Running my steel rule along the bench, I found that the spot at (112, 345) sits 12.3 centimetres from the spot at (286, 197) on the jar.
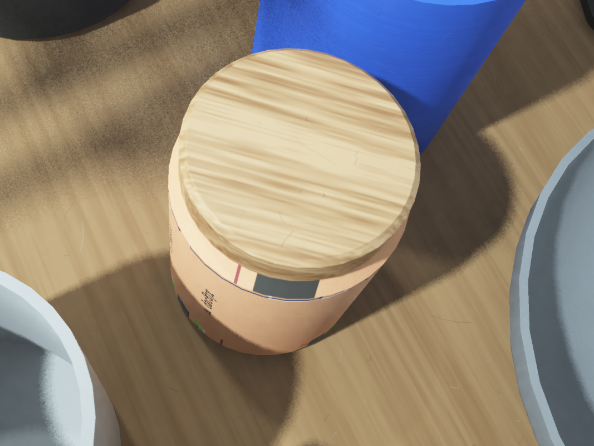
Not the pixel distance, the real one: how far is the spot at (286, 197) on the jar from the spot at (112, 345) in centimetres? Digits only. 12.3
